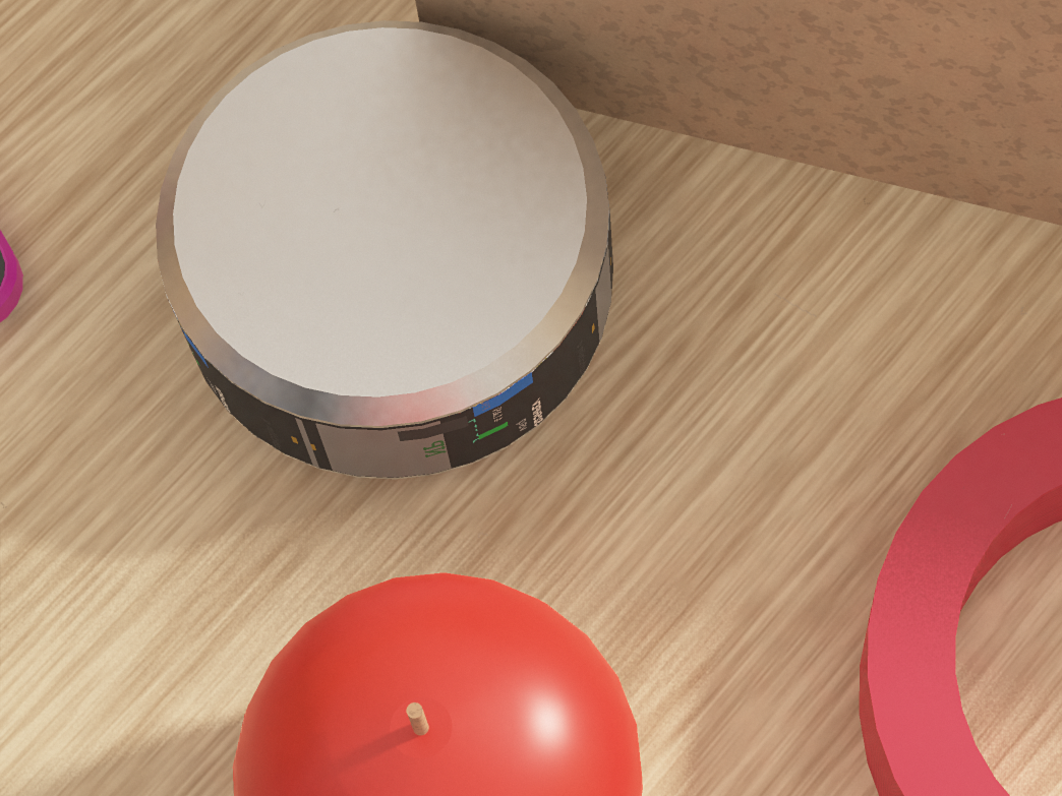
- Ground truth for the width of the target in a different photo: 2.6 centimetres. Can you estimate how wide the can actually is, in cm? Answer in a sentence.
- The span of the can from edge to edge is 8.3 cm.
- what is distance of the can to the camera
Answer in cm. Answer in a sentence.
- The range from the camera to the can is 46.1 cm.
